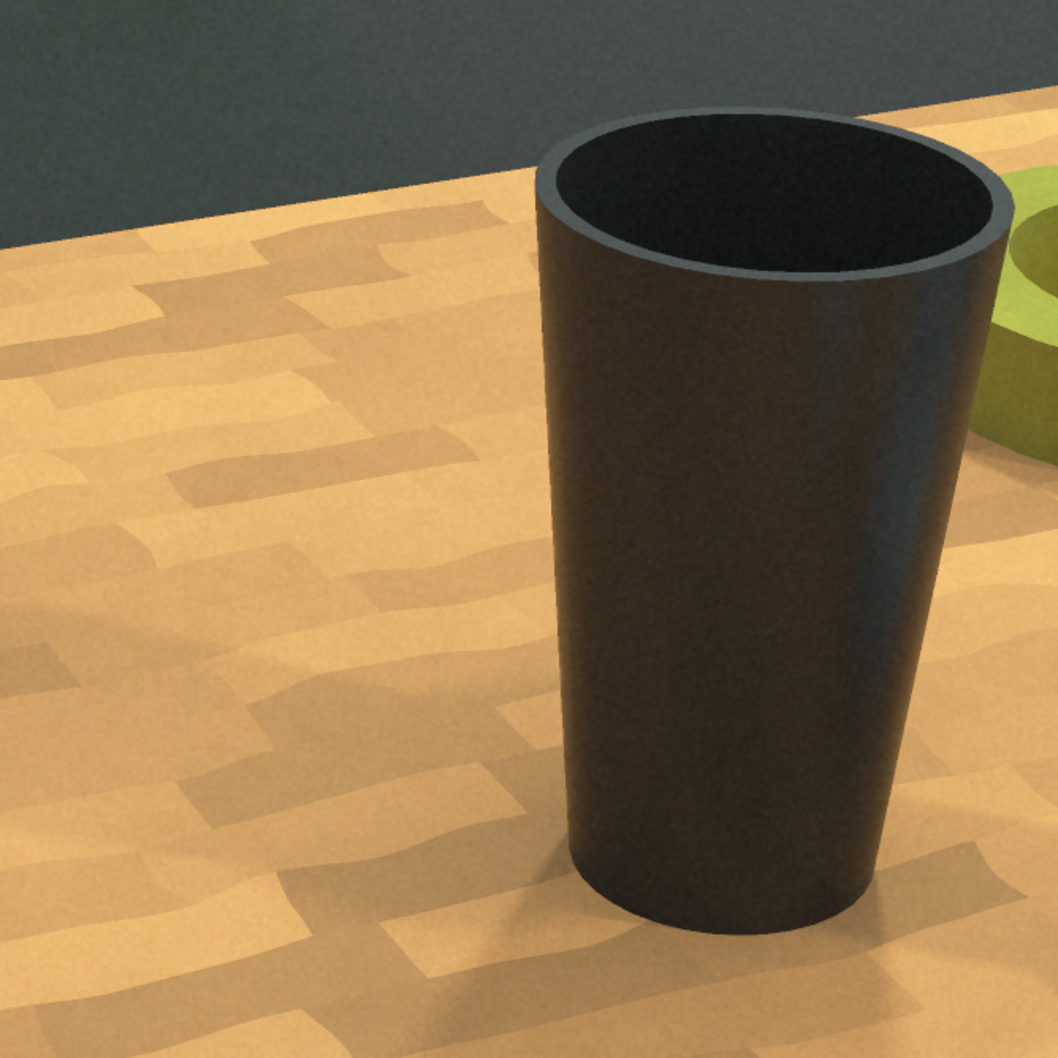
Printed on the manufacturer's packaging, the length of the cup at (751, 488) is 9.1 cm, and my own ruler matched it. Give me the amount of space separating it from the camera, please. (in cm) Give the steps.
Physical size = 9.1 cm (from the question)
Endpoints: (623, 908), (792, 110)
Size in the image = √((792 - 623)² + (908 - 110)²) = 816 px
Focal length ≈ 3520 px
Depth = focal length × physical size / size in the image = 3520 × 9.1 / 816 = 39.3 cm
